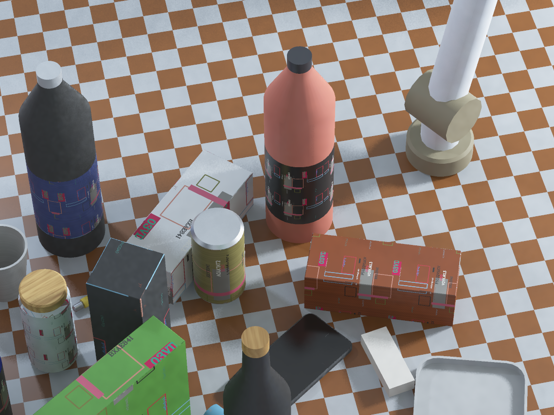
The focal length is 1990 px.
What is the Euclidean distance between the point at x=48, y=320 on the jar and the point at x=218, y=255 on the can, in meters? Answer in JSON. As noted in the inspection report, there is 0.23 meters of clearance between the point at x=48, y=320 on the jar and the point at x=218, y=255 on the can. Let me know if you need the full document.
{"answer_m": 0.23}

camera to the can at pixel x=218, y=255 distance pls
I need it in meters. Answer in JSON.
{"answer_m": 2.49}

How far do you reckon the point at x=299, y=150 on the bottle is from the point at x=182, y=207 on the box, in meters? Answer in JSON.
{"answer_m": 0.19}

